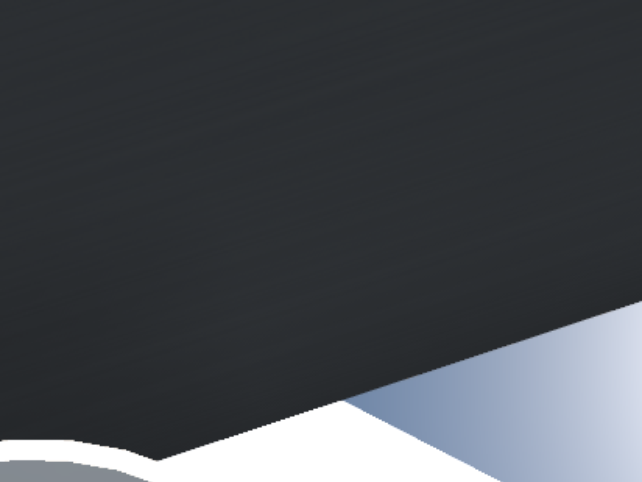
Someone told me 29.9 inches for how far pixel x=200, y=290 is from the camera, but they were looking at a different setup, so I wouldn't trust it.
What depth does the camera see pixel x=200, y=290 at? 16.2 inches.
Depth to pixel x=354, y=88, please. 14.9 inches.
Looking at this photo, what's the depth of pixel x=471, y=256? 17 inches.
